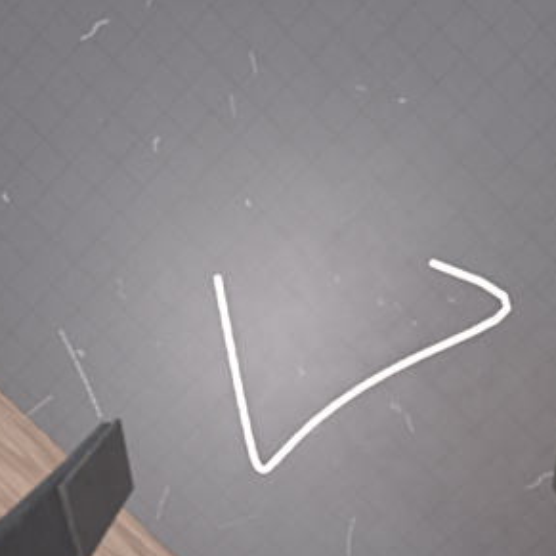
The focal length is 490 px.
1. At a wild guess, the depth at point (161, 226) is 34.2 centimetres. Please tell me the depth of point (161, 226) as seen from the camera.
Approximately 31.7 centimetres.
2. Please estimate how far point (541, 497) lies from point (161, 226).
My estimate is 29.5 centimetres.
